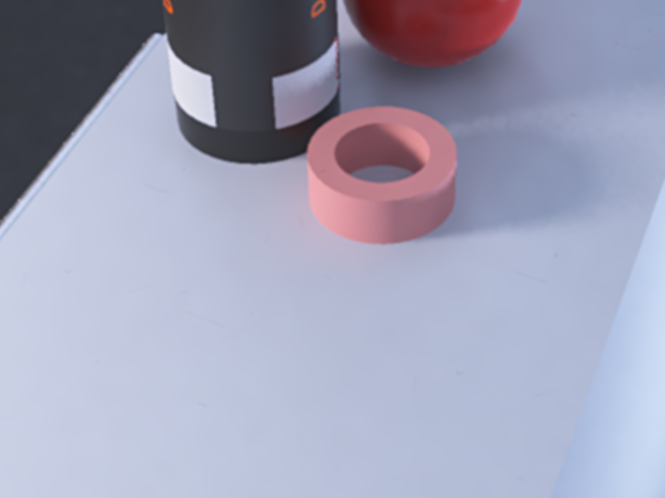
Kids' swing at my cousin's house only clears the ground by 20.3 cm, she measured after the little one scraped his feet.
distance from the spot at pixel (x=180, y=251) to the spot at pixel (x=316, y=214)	4.8 cm
